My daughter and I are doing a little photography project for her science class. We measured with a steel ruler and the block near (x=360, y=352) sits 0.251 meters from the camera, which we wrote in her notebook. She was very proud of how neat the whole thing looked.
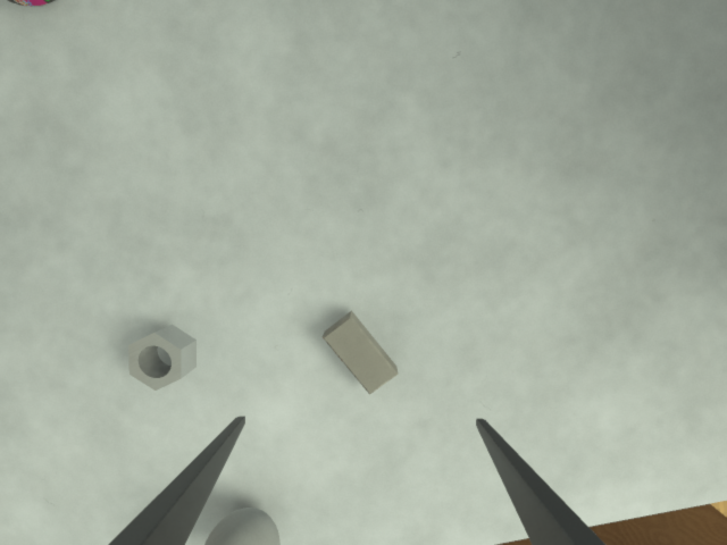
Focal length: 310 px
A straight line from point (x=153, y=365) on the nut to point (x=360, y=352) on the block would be 0.178 meters long.
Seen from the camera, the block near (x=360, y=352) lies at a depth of 0.251 meters.
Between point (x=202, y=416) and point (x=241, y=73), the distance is 0.291 meters.
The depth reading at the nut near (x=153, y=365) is 0.267 meters.
